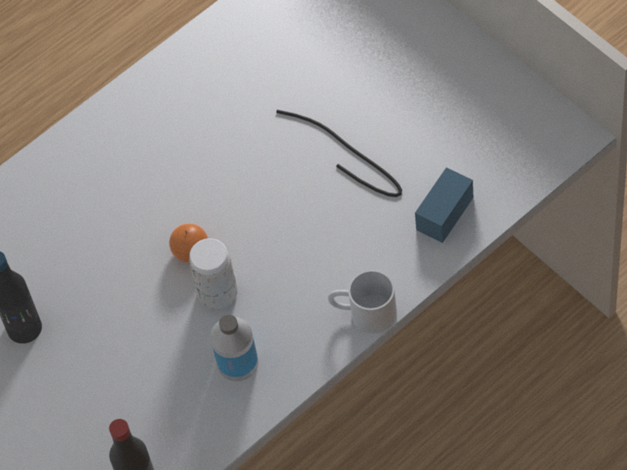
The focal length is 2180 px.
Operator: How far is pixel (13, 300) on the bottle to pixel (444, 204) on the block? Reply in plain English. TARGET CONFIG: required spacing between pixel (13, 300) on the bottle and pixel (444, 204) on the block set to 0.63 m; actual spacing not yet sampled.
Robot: 0.74 m or so.
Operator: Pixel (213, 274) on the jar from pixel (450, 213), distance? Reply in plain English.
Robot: I'd say 0.42 m.
